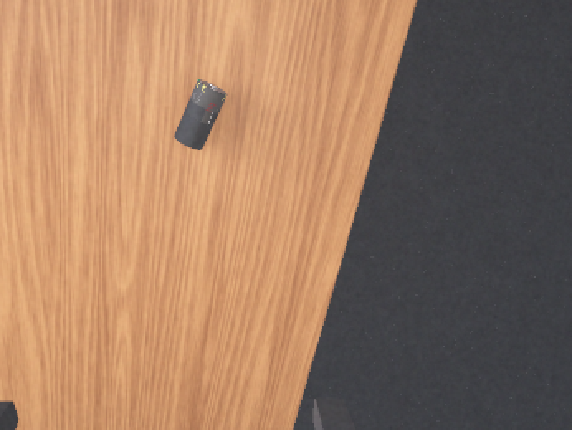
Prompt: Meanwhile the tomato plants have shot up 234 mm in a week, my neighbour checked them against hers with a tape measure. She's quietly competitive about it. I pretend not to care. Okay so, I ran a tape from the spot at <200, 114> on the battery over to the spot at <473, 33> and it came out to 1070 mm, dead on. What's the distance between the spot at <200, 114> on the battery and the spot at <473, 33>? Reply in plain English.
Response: Based on your figure, 1070 mm.

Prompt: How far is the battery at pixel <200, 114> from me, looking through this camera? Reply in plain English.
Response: That's 440 mm.

